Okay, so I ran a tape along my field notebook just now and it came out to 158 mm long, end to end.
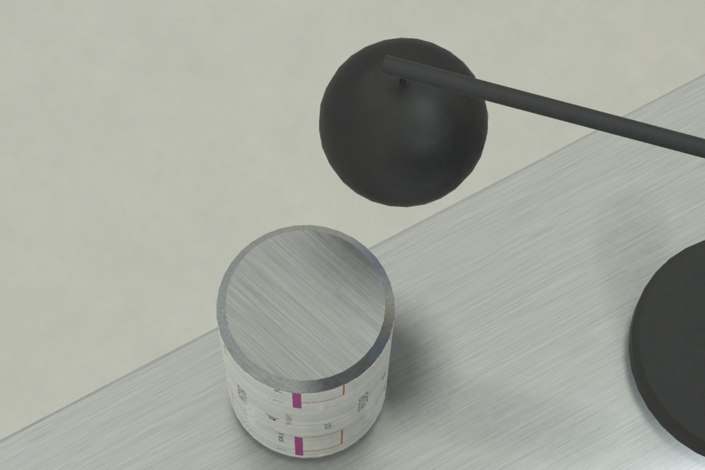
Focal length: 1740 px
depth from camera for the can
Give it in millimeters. 710 mm
